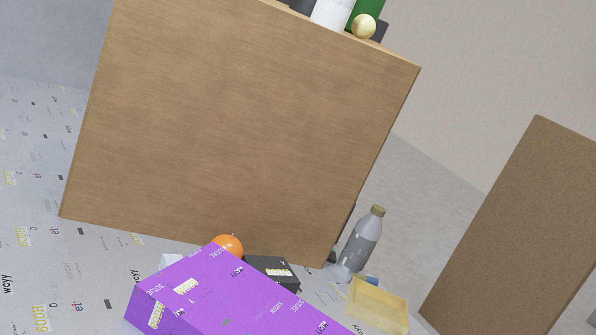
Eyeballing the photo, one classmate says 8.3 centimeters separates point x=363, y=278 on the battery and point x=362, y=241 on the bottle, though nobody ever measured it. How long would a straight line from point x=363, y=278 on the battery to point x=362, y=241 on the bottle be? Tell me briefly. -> Looks like 7.7 centimeters.
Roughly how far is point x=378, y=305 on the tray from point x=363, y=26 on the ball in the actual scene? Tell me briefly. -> 52.5 centimeters or so.
